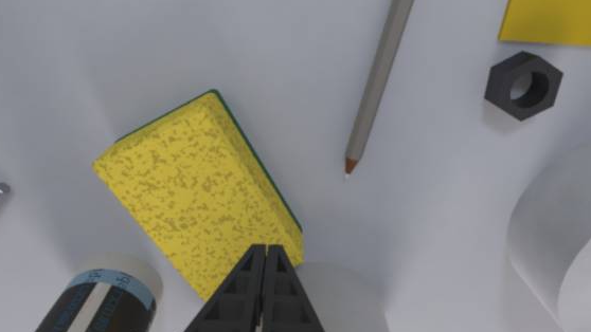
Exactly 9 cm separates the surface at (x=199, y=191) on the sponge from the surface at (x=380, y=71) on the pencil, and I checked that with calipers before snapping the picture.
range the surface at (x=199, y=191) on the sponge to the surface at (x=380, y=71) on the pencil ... 9 cm
